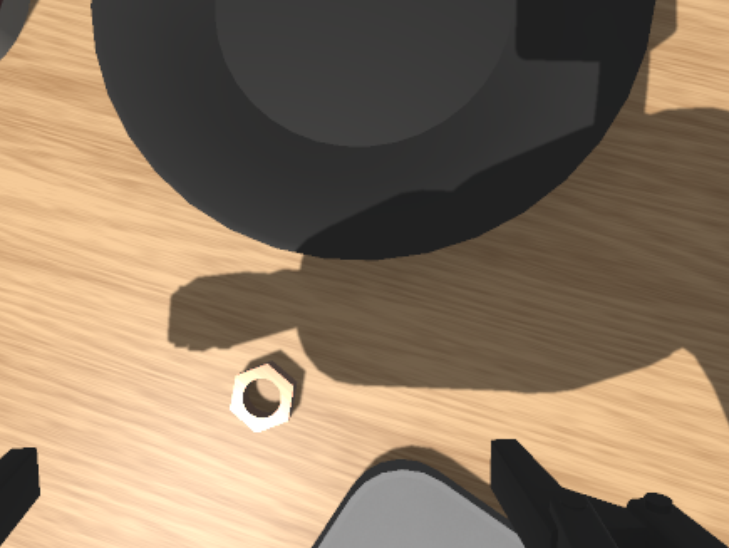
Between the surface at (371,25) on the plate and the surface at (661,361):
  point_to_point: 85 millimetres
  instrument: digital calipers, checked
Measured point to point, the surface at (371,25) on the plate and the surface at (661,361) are 85 millimetres apart.
